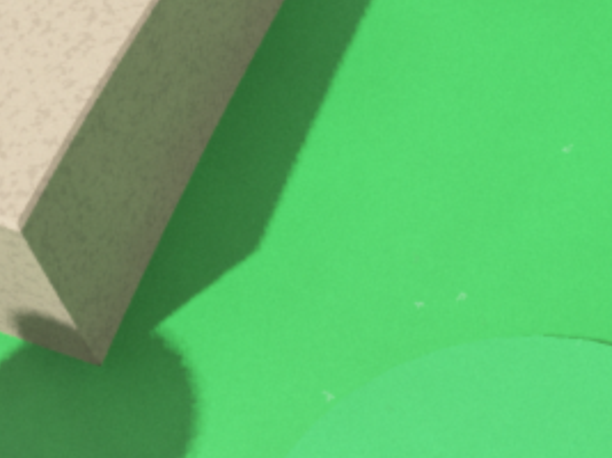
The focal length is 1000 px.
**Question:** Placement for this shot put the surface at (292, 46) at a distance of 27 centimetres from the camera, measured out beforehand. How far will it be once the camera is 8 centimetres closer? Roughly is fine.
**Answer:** 19 centimetres.

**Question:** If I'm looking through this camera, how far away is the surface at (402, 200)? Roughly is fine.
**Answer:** 24 centimetres.

